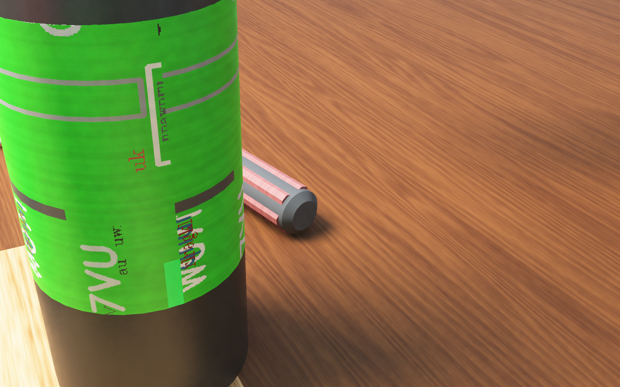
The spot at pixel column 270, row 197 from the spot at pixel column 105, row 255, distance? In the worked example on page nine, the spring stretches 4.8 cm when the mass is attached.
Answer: 11.3 cm
